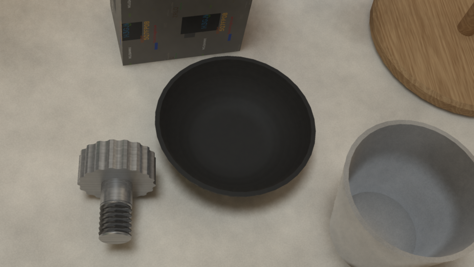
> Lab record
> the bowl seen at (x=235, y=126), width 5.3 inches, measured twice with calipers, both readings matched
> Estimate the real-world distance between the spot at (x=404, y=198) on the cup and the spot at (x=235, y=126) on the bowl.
Approximately 6.3 inches
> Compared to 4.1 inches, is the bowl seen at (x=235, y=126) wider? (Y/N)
Y
